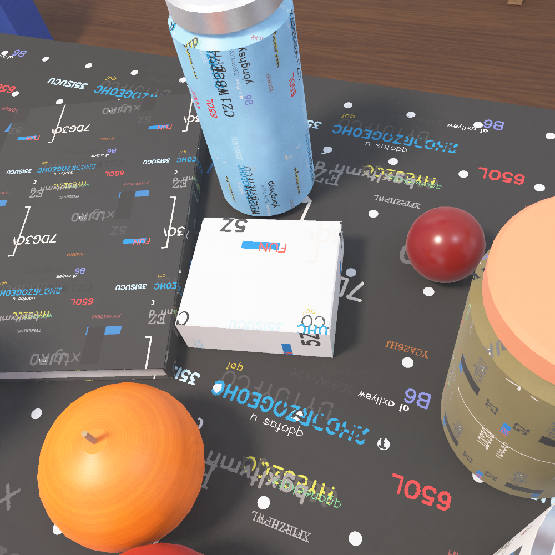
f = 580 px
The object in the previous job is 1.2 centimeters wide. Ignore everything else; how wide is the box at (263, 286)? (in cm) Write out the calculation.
Distance ≈ 32.4 cm
Edges: (187, 278), (339, 289)
Apparent size = √((339 − 187)² + (289 − 278)²) = 152 px
Real size = distance × apparent size ÷ focal length = 32.4 × 152 ÷ 580 = 8.5 cm
